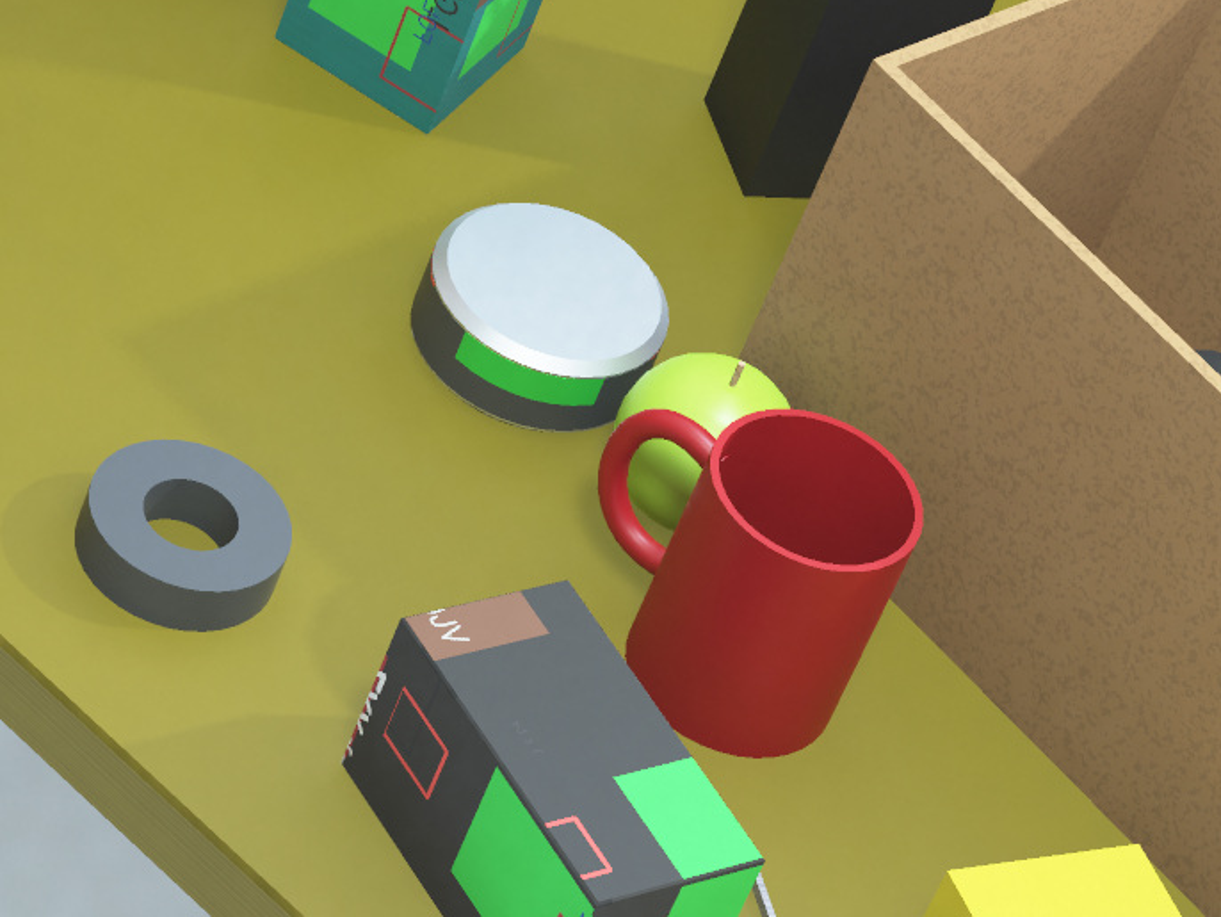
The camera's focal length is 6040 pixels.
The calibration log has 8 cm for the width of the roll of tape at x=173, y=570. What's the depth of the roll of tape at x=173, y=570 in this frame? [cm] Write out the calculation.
Physical span = 8.0 cm (as stated)
Edge pixels: (86, 497), (280, 574)
Span in the image = √((280 − 86)² + (574 − 497)²) = 209 px
Depth = focal length × physical span ÷ span in the image = 6040 × 8.0 ÷ 209 = 231.2 cm
